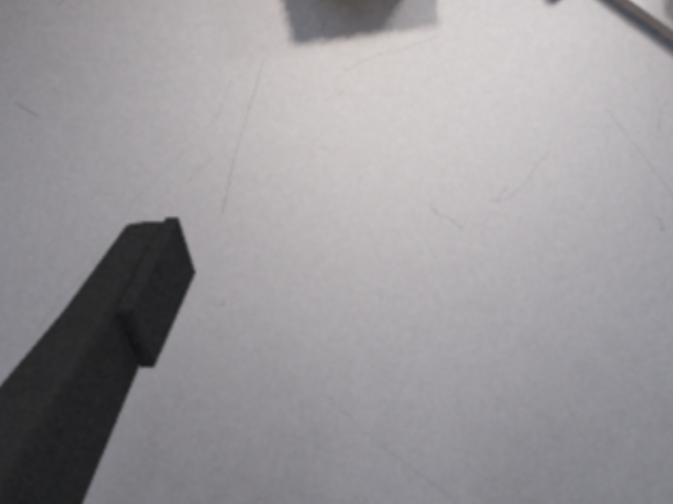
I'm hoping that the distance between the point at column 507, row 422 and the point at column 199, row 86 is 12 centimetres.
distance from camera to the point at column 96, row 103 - 15.5 centimetres
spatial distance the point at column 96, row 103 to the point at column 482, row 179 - 7.7 centimetres
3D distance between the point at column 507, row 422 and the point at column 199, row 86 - 9 centimetres
